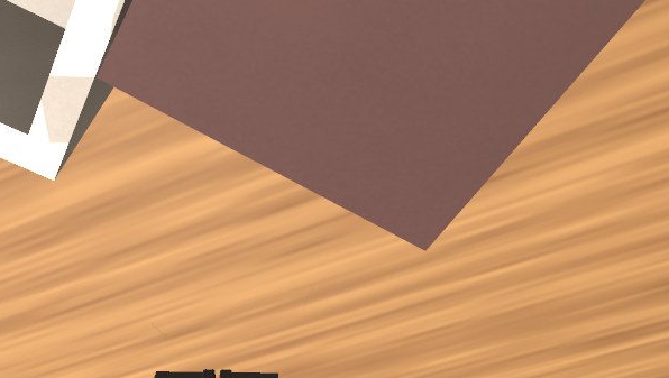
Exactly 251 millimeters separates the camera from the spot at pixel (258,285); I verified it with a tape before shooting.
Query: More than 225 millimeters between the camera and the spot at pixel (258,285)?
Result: yep
